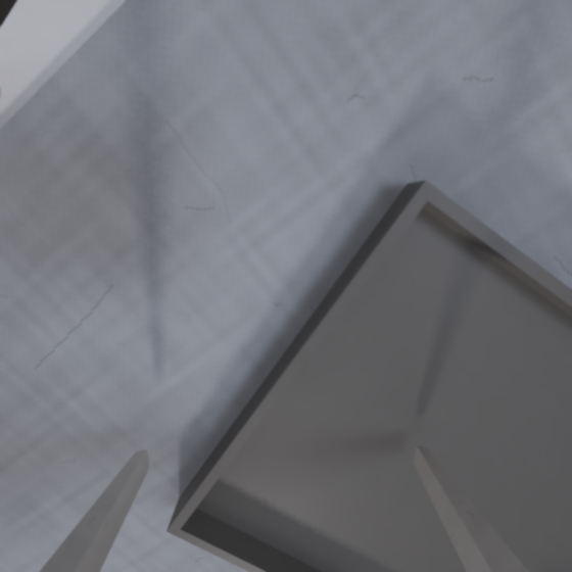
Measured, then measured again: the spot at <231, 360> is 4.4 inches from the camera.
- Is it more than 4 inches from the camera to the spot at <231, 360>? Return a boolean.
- true
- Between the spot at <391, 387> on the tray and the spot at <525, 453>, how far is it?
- 2.3 inches
